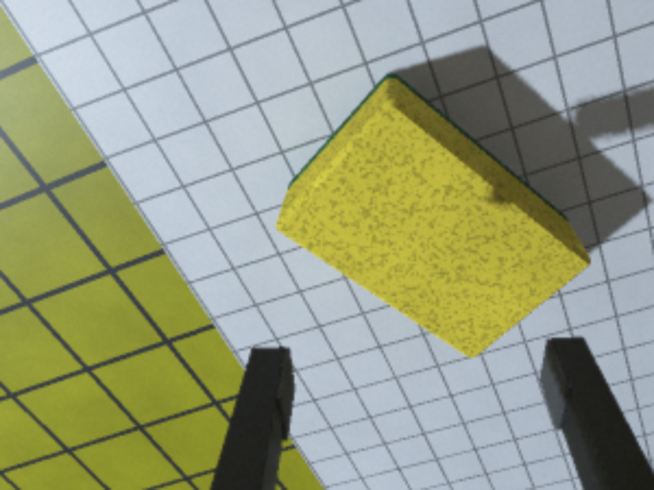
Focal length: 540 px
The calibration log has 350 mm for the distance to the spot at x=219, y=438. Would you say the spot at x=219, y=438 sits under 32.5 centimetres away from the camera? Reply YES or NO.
NO
